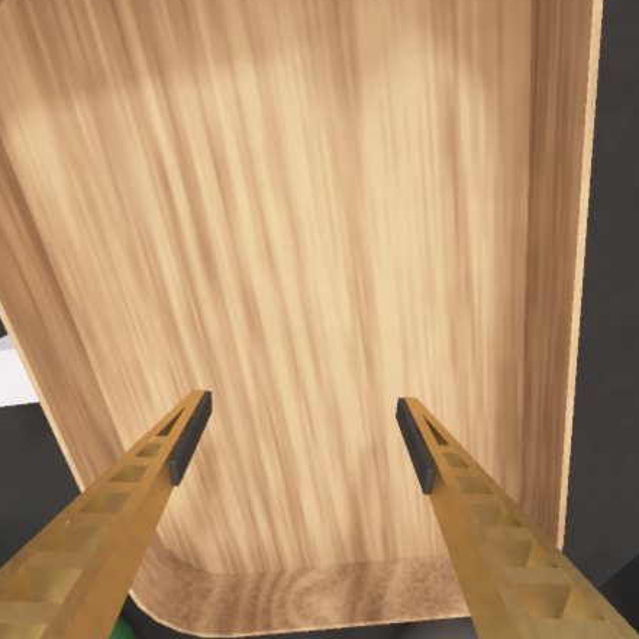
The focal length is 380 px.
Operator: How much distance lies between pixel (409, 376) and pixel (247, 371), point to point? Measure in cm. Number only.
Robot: 7
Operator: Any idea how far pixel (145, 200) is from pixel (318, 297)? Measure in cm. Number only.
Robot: 7
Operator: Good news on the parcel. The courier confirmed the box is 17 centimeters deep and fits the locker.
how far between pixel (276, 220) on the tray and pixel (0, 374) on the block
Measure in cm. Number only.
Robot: 12
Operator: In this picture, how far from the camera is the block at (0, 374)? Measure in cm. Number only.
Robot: 14
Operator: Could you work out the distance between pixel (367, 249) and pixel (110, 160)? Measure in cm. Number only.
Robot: 10
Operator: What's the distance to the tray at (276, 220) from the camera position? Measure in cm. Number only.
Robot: 14
